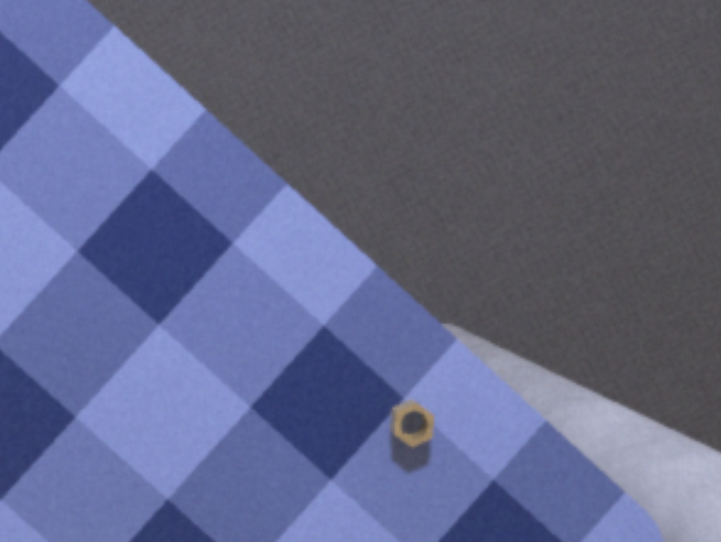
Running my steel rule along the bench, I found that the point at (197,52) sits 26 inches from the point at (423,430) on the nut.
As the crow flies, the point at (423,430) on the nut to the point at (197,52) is 26 inches.
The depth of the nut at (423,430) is 8.3 inches.
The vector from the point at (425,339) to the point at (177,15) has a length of 26.1 inches.
